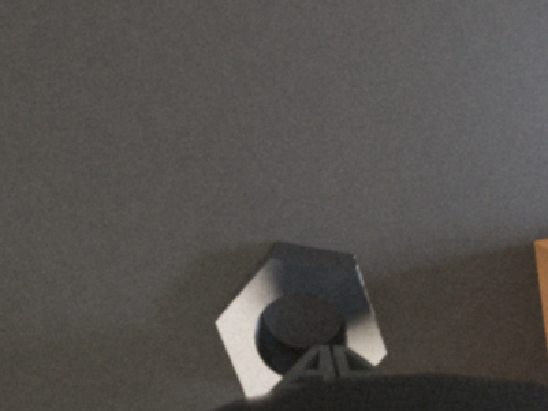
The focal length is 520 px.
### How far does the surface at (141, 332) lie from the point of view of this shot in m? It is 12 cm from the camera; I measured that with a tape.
0.12

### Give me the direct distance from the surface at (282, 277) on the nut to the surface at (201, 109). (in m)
0.04

